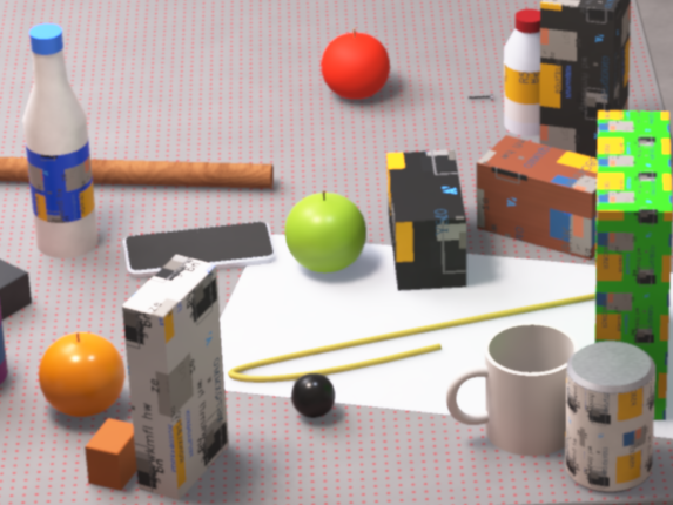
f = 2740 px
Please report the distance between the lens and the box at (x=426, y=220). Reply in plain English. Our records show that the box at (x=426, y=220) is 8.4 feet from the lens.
That's 8.4 feet.

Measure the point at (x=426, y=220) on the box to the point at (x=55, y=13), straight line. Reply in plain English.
2.4 feet

